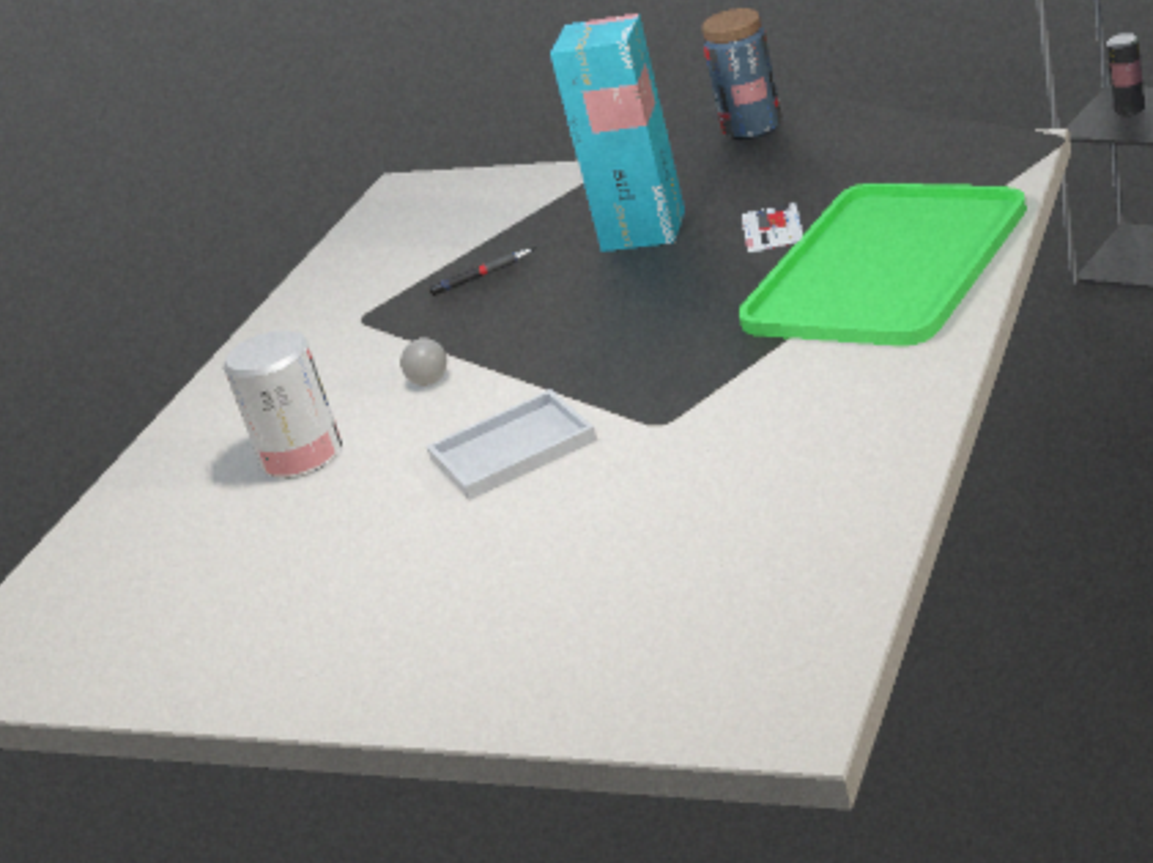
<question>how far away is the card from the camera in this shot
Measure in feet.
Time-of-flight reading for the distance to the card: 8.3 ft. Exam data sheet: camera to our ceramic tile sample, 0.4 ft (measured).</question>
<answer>8.3 ft</answer>
